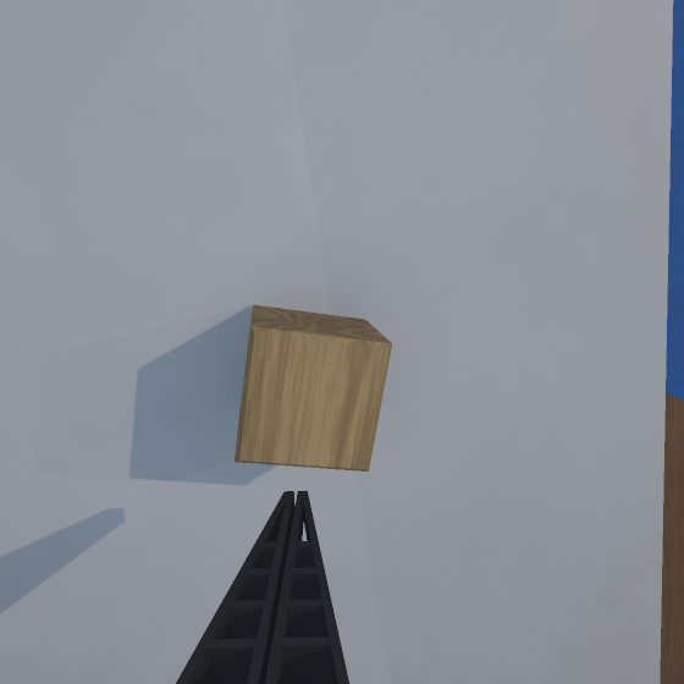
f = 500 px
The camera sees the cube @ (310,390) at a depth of 14.7 centimetres.
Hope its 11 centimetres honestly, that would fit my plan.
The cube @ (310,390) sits 14.7 centimetres from the camera.
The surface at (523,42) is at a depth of 17.5 centimetres.
